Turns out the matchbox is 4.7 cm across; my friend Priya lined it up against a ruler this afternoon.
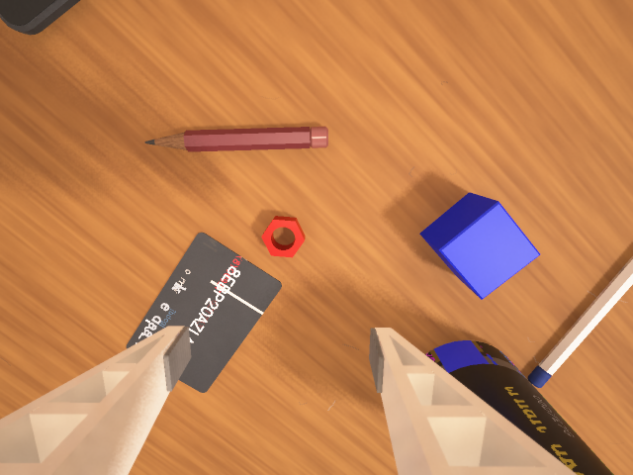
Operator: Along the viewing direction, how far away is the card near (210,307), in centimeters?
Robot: The depth is 20.6 centimetres.
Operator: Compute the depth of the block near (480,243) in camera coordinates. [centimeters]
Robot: The depth is 16.4 centimetres.
